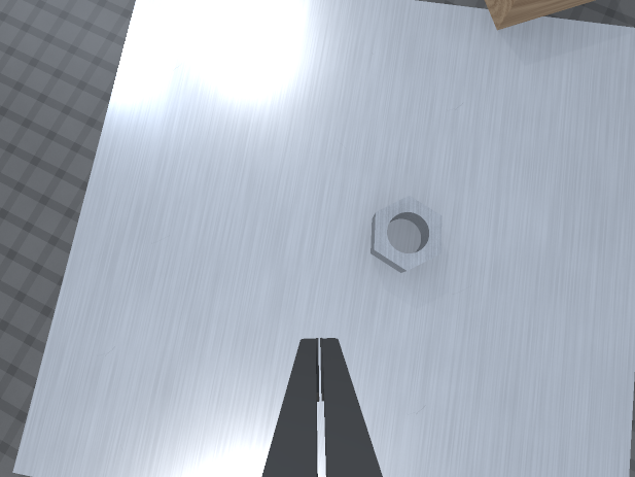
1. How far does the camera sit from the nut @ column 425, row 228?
Around 229 millimetres.
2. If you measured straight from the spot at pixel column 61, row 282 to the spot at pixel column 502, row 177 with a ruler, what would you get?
Around 292 millimetres.
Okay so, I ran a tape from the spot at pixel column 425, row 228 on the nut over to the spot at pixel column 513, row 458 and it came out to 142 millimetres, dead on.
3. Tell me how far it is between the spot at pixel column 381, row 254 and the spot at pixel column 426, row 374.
Around 78 millimetres.
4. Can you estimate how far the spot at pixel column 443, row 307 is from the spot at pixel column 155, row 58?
Around 255 millimetres.
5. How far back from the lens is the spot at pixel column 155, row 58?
Around 267 millimetres.
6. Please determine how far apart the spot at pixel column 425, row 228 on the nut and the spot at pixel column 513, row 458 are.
142 millimetres.
